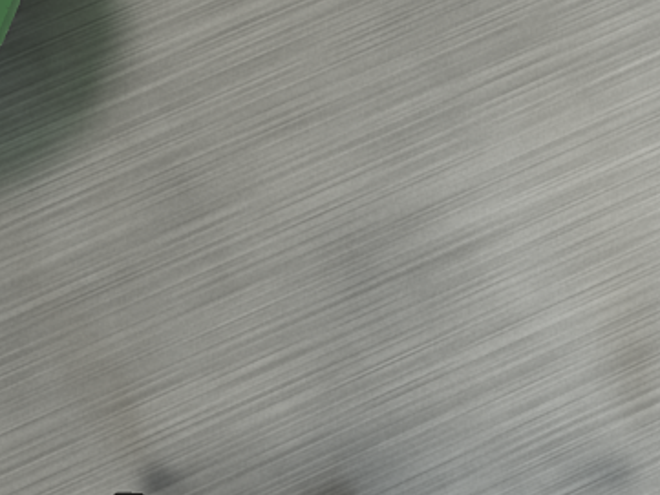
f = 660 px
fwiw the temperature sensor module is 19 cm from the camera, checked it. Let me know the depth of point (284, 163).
It's roughly 14.5 cm from the lens.
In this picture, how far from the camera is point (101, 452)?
About 14.5 cm.
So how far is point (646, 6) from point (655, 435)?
They're about 9.5 cm apart.
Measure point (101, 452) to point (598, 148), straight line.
12.6 cm or so.
